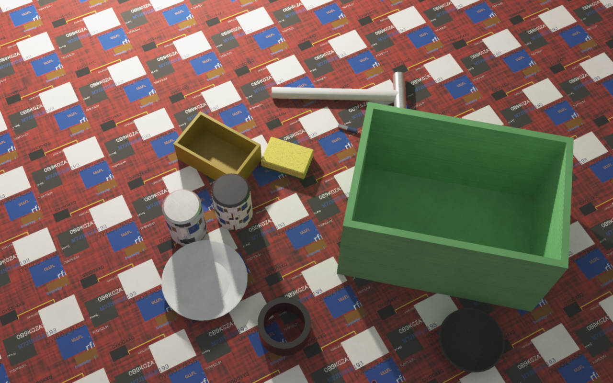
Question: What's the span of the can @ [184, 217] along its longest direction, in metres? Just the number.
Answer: 0.11

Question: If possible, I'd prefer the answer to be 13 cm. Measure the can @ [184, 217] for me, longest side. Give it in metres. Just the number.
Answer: 0.11

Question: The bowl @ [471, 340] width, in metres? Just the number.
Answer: 0.12

